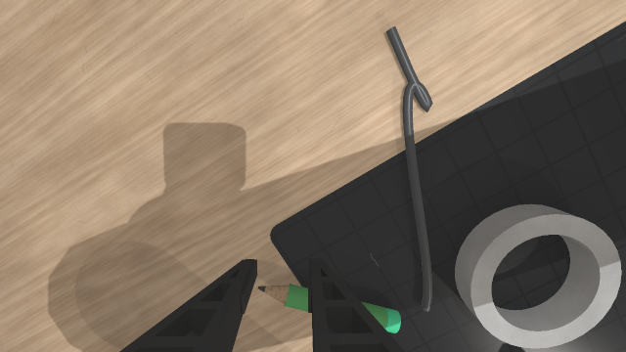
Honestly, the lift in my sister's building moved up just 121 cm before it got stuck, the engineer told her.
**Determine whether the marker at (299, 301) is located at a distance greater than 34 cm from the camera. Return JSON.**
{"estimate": false}

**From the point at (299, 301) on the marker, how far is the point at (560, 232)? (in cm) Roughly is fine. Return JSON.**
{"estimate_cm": 19}

